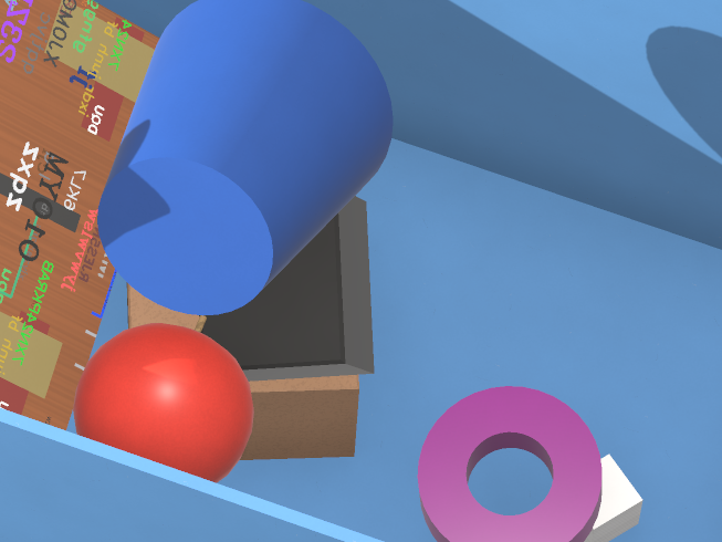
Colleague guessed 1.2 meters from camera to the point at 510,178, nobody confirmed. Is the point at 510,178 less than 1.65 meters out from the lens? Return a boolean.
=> False
